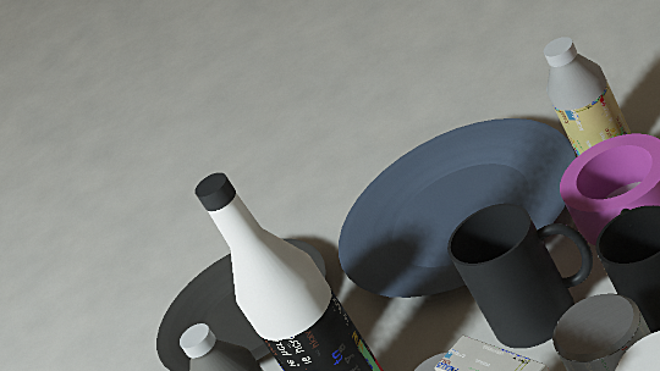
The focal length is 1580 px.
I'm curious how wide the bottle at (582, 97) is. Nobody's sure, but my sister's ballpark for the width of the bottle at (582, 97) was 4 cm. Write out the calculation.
Distance ~ 154.5 cm
Endpoints: (552, 105), (606, 80)
Apparent span = sqrt((606 - 552)**2 + (105 - 80)**2) = 60 px
True span = distance * apparent span / focal length = 154.5 * 60 / 1580 = 5.9 cm
